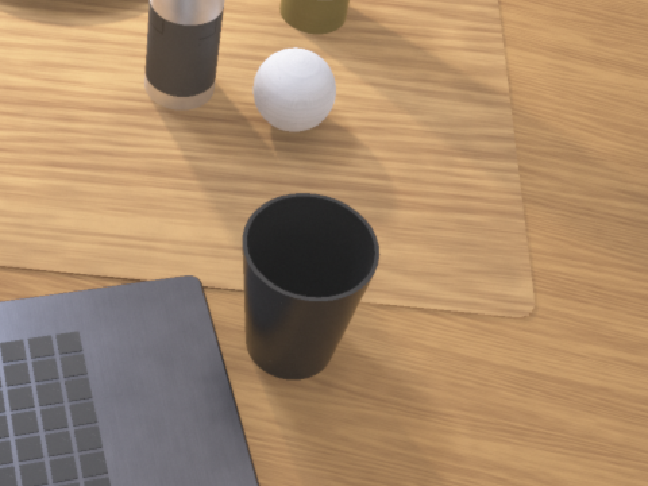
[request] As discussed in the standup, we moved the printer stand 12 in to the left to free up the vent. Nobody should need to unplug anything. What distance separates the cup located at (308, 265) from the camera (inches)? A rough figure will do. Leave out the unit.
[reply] 37
